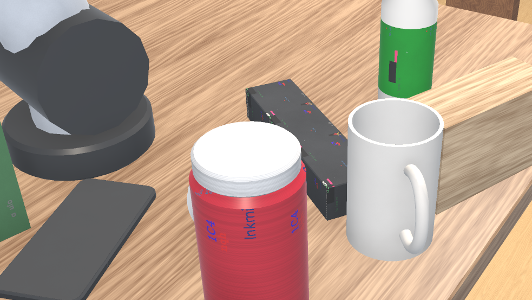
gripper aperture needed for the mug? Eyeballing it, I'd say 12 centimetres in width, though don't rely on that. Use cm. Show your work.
Distance: about 59.7 cm
Edge pixels: (347, 178), (437, 180)
Apparent size = sqrt((437 - 347)^2 + (180 - 178)^2) = 90 px
Focal length: about 760 px
Real size = distance * apparent size / focal length = 59.7 * 90 / 760 = 7.1 cm
